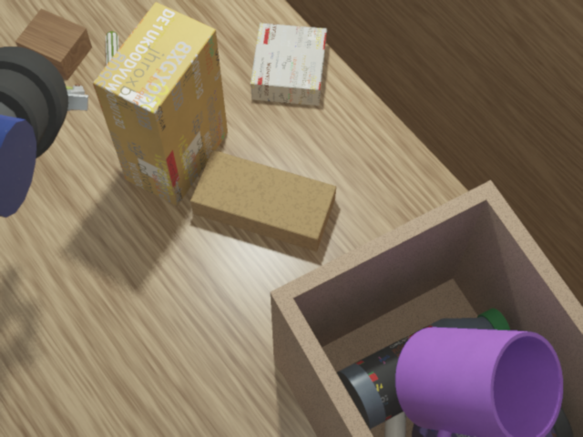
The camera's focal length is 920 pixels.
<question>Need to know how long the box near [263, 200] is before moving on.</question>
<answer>130 mm.</answer>
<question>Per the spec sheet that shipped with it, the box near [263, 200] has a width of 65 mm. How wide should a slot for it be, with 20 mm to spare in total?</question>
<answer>85 mm.</answer>
